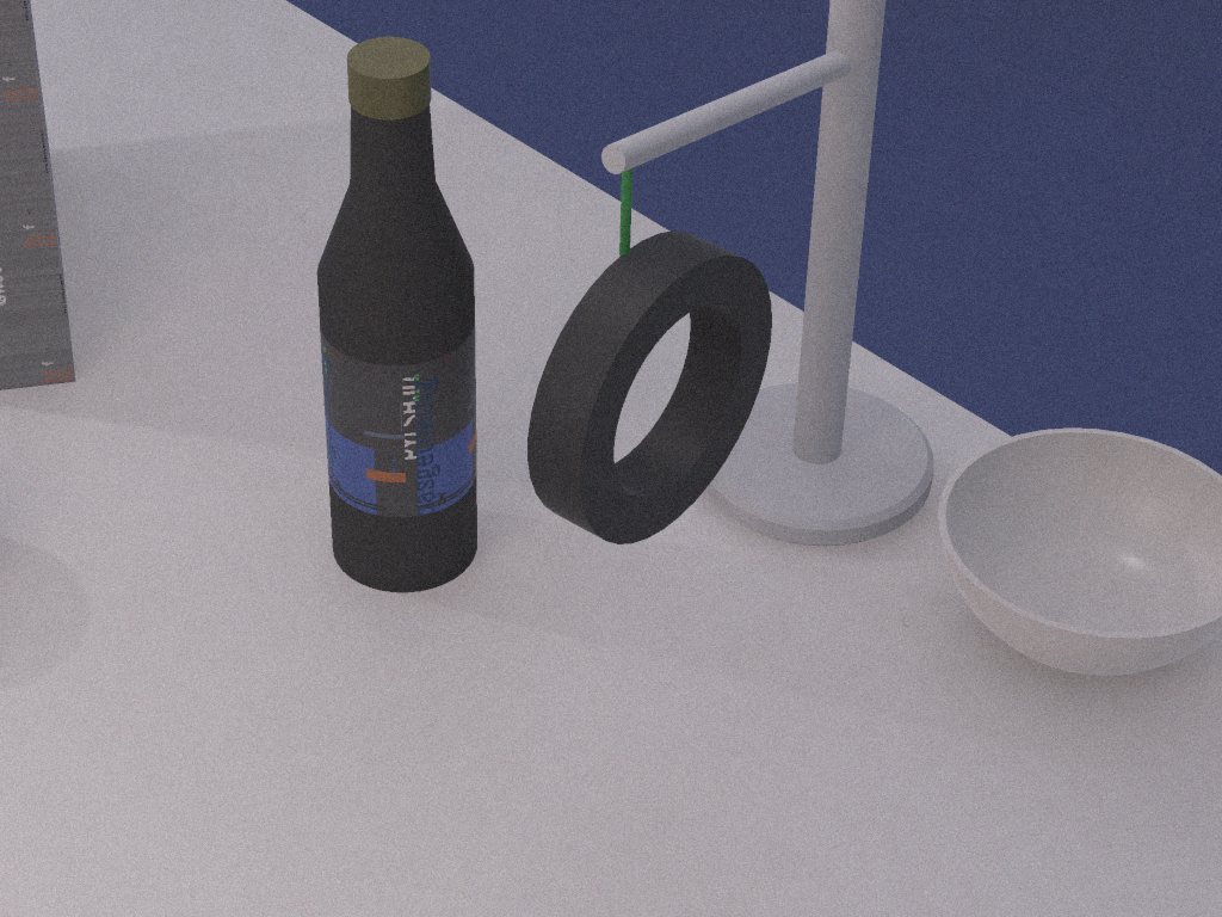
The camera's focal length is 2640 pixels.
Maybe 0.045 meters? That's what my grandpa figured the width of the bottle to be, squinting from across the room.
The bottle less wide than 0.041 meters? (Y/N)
N.
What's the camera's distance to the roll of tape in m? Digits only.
0.911
